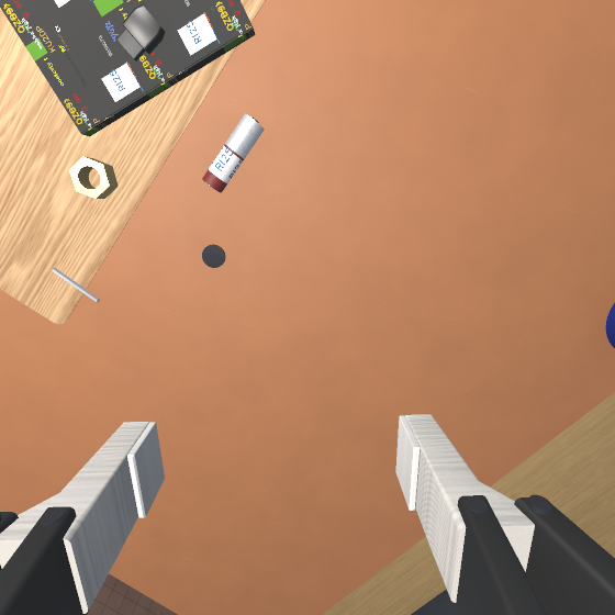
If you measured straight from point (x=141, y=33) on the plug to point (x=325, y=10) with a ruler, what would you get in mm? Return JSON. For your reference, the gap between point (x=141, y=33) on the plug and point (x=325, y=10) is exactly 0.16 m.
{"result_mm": 160}

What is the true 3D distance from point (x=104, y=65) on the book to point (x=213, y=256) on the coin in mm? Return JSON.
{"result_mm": 189}

